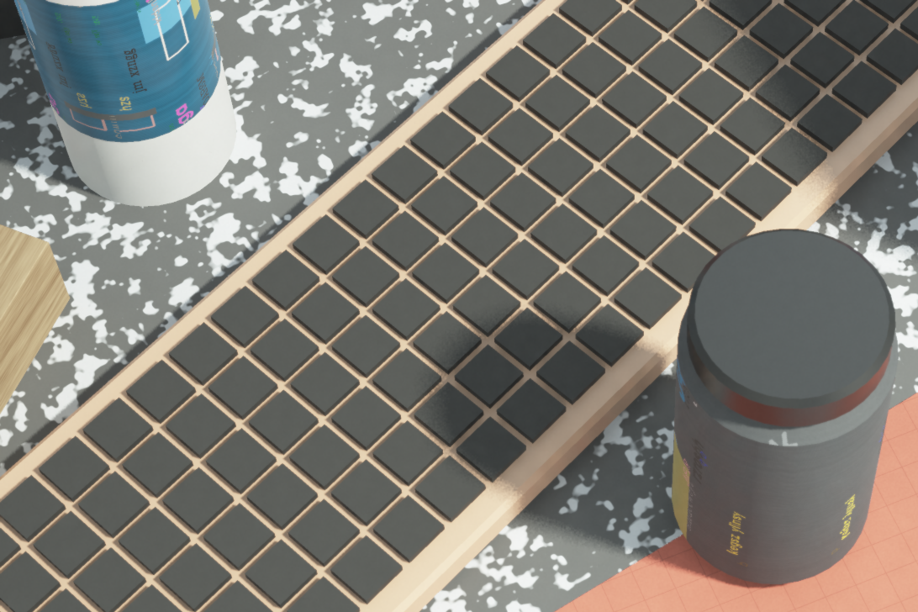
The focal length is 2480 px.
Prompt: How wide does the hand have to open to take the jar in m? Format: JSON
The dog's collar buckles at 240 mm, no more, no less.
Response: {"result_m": 0.062}

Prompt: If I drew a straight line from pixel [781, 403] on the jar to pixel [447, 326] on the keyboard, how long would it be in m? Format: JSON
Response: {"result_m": 0.168}

